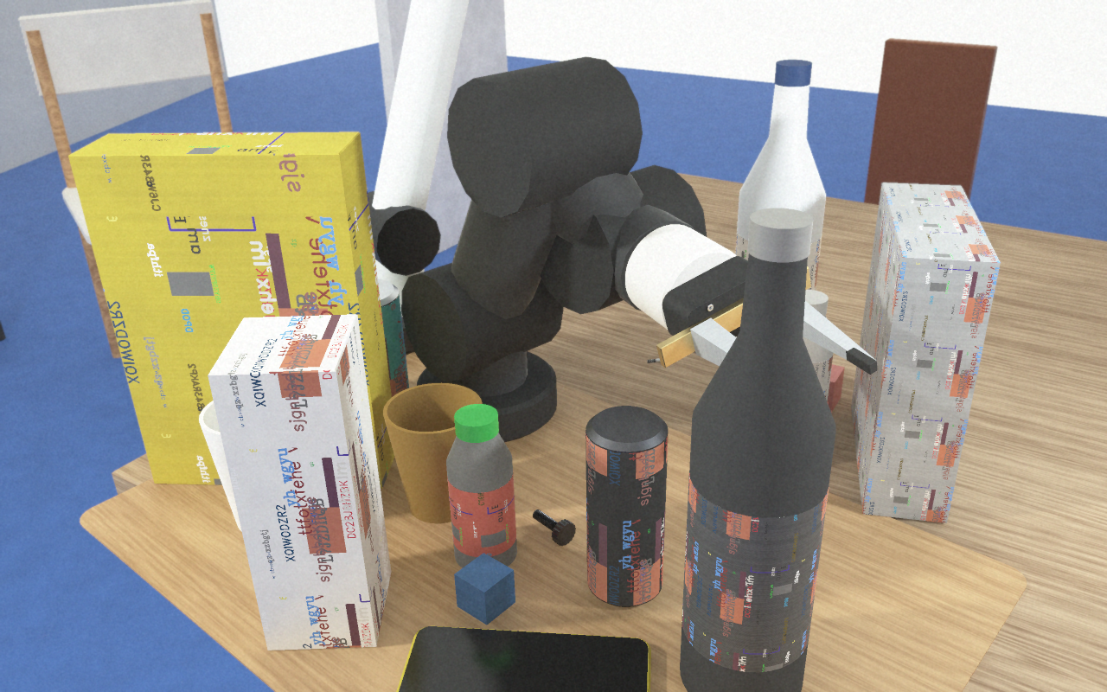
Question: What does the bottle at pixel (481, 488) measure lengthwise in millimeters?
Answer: 109 millimetres.

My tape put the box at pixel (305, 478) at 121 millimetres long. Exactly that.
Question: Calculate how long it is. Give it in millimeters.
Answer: 121 millimetres.

